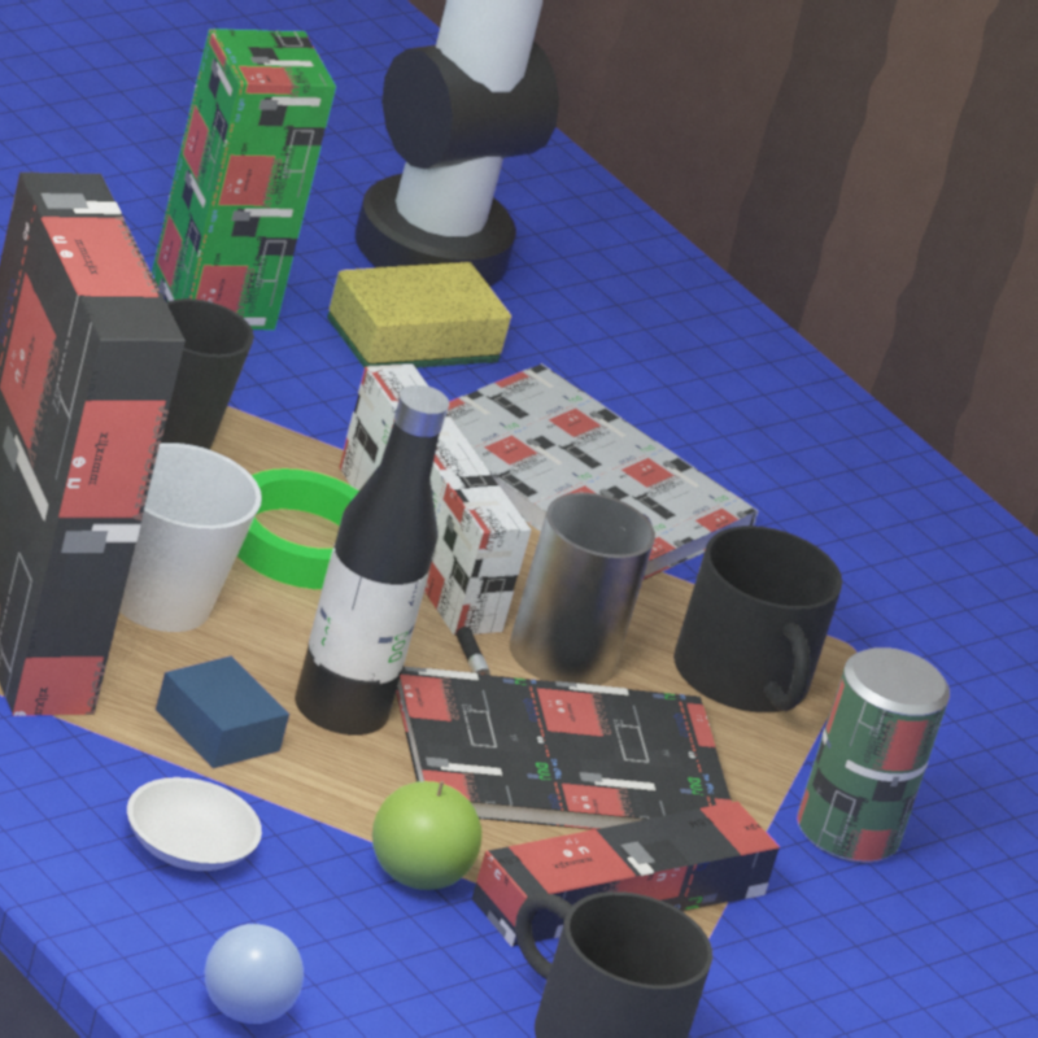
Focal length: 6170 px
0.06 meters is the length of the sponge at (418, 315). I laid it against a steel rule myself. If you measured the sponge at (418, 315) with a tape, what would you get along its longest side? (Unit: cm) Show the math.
Physical size ≈ 6.0 cm, as given
No estimate is needed, so the answer is 6.0 cm.
